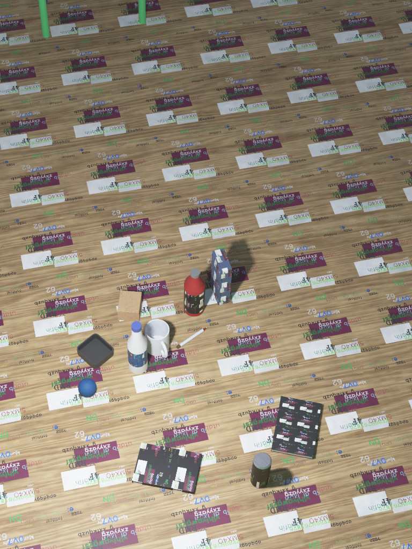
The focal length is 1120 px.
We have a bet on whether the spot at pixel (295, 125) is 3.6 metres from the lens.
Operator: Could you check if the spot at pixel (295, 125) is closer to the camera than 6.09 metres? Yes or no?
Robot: Yes
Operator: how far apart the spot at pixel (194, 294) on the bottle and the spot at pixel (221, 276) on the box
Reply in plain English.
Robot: The direct distance between the spot at pixel (194, 294) on the bottle and the spot at pixel (221, 276) on the box works out to 0.1 metres.
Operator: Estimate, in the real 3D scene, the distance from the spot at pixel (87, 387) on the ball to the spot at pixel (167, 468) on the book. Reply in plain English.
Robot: Going straight from the spot at pixel (87, 387) on the ball to the spot at pixel (167, 468) on the book covers 0.35 metres.
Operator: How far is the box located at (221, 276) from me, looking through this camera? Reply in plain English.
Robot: The box located at (221, 276) sits 3.49 metres from the camera.
